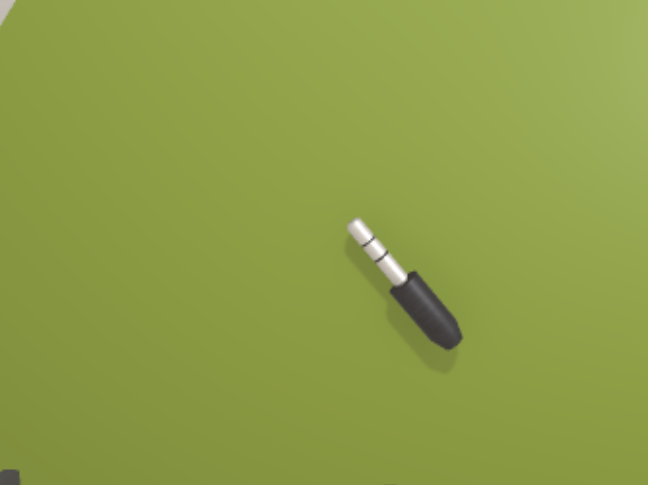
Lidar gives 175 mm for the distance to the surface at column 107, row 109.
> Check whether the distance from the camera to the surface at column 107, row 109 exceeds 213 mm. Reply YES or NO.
NO
